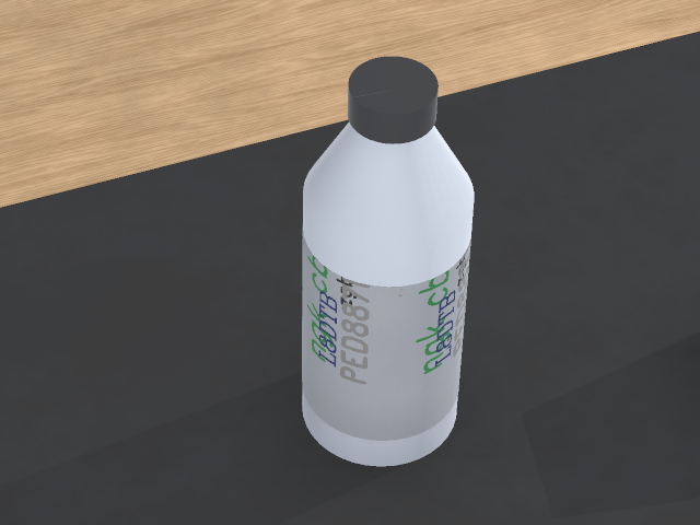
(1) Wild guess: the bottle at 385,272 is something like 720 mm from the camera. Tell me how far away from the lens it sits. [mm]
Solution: 715 mm.
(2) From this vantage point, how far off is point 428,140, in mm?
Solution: 703 mm.
